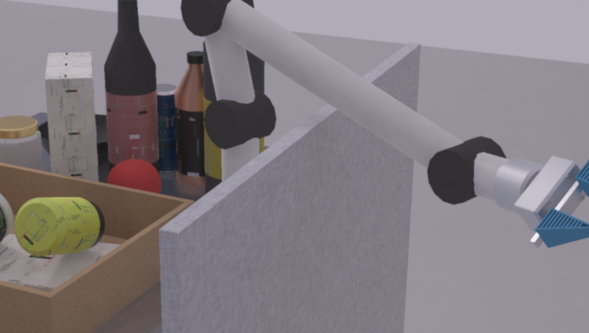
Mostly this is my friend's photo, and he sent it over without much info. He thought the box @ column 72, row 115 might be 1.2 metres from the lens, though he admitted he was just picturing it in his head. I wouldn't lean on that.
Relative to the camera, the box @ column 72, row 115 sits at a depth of 1.43 metres.
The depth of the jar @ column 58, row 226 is 1.24 metres.
